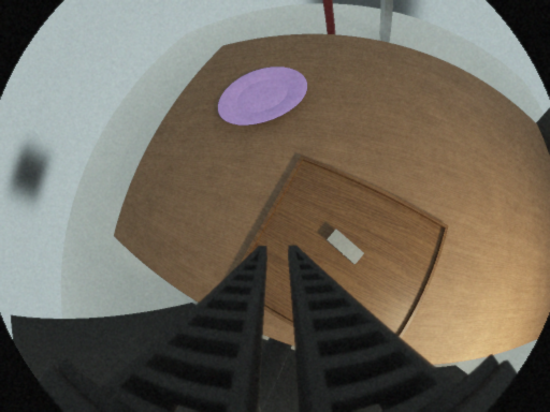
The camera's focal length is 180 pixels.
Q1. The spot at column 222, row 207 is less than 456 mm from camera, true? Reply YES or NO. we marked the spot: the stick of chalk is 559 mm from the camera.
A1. YES

